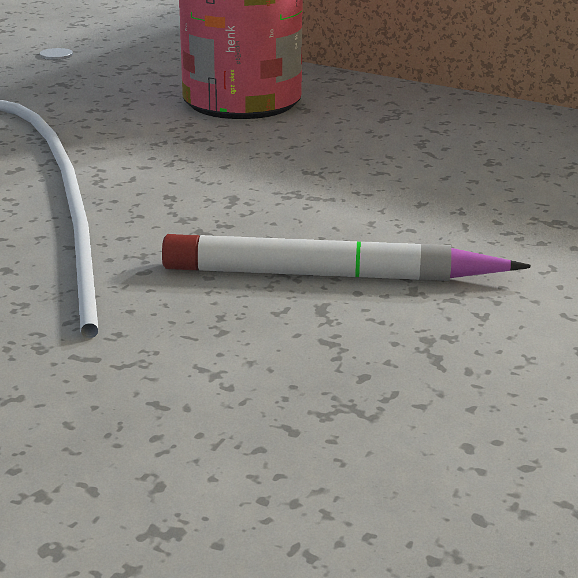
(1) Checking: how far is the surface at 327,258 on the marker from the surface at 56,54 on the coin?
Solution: 35.1 centimeters
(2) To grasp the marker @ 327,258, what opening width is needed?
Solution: 1.4 centimeters
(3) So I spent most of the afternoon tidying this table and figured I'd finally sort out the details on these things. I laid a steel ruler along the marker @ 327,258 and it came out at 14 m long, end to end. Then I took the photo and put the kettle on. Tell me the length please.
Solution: About 14.1 centimeters, going by the photo. Is 14 m a typo?
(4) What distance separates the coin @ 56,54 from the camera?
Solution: 71.3 centimeters
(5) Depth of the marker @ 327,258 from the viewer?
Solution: 43.3 centimeters
